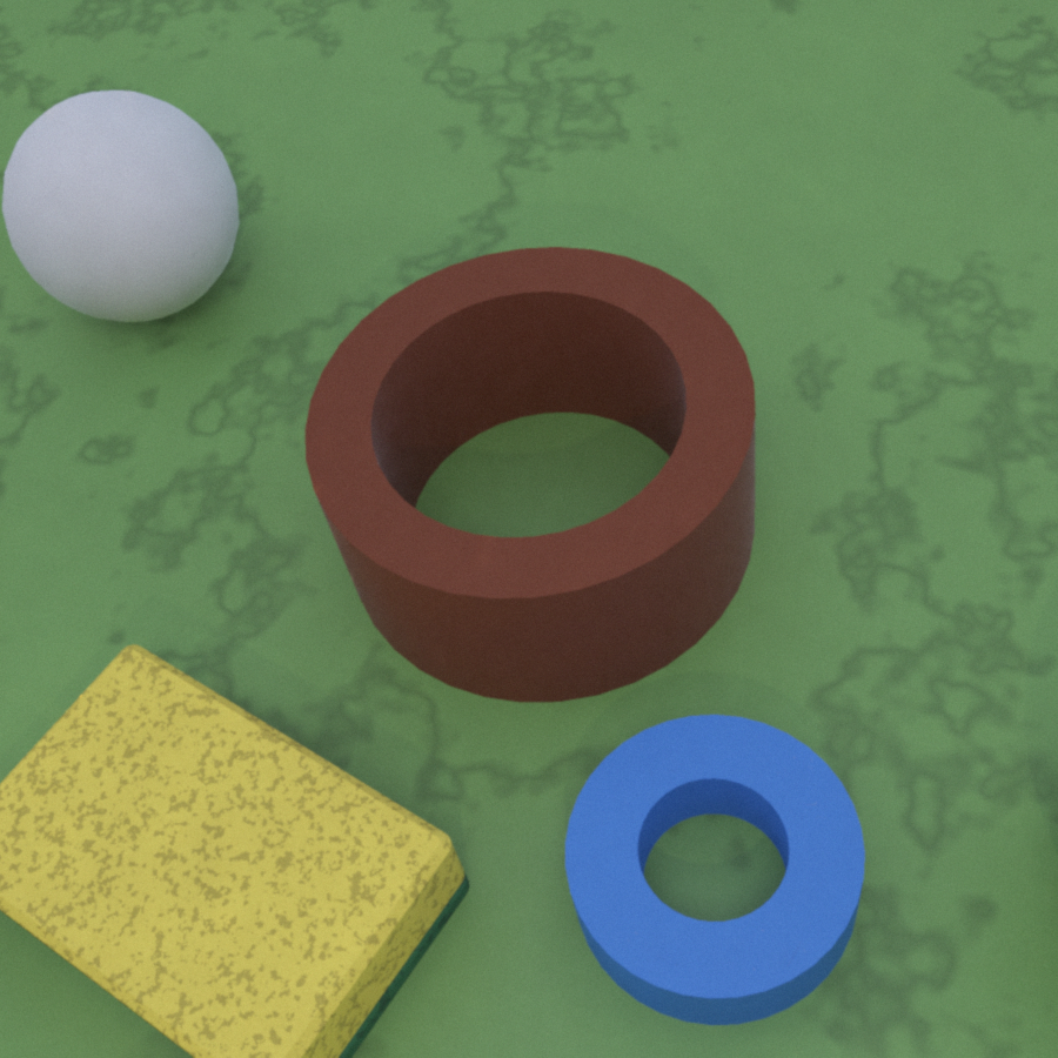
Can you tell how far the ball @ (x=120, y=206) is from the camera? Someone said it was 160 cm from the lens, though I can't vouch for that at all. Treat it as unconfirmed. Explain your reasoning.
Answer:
Physical size ≈ 6.4 cm
Edge pixels: (2, 206), (236, 206)
Size in the image = 236 − 2 = 234 px
Focal length ≈ 1400 px
Distance = focal length × physical size / size in the image = 1400 × 6.4 / 234 = 38.3 cm
